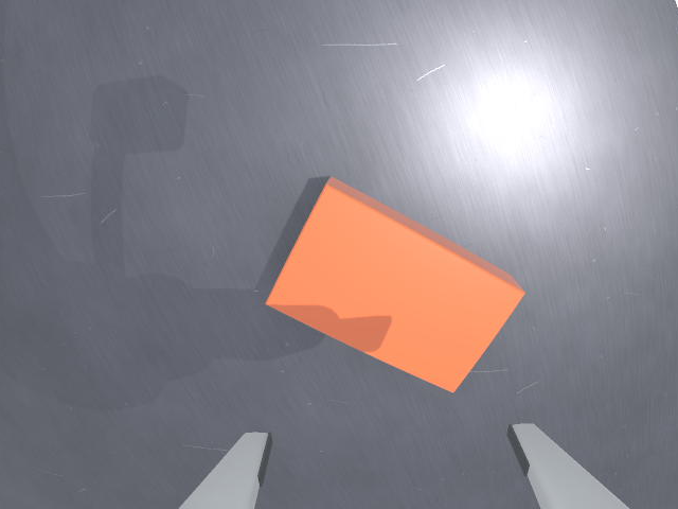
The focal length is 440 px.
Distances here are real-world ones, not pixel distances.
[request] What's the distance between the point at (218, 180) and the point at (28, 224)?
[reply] 0.15 metres
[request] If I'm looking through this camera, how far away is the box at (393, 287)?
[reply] 0.216 metres
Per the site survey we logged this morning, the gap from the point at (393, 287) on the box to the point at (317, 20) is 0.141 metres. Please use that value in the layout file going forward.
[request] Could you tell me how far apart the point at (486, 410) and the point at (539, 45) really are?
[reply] 0.225 metres
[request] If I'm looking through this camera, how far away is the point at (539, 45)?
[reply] 0.197 metres
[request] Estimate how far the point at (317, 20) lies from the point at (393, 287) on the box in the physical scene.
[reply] 0.141 metres
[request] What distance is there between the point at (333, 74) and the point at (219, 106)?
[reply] 0.062 metres
